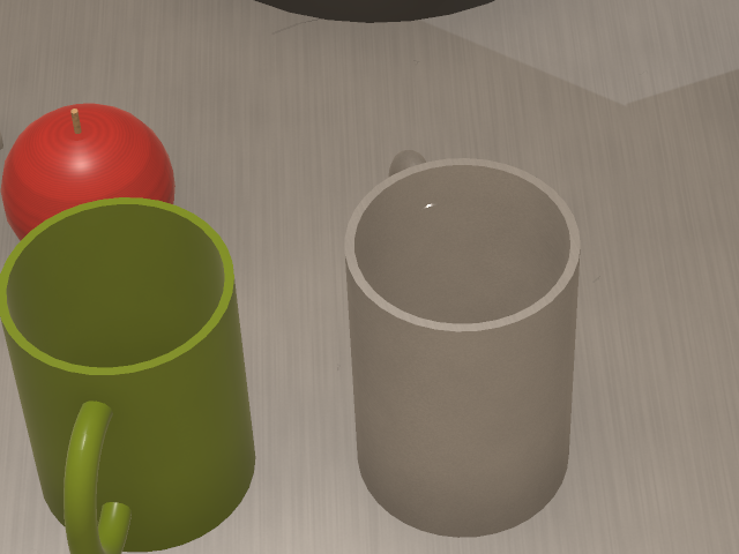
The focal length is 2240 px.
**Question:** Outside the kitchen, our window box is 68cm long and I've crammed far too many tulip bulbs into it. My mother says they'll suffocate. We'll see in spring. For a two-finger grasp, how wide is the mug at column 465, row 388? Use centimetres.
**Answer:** 7.1

